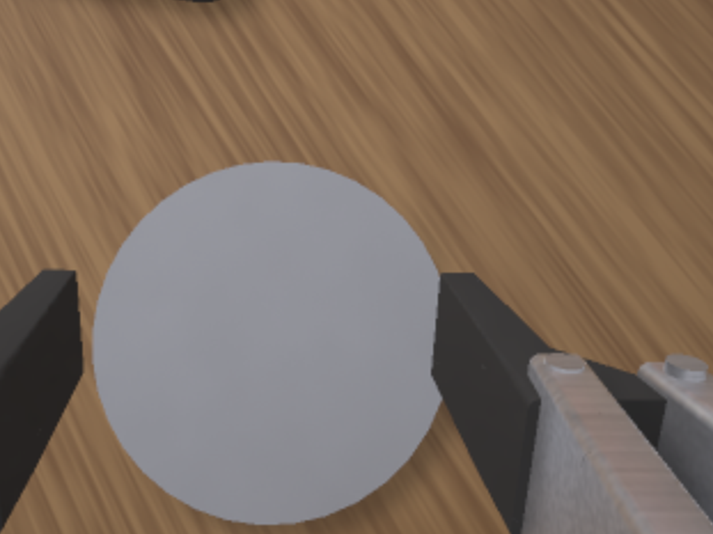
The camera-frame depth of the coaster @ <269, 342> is 19 cm.
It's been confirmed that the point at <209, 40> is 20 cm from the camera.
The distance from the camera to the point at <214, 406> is 17 cm.
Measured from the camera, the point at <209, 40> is 20 cm away.
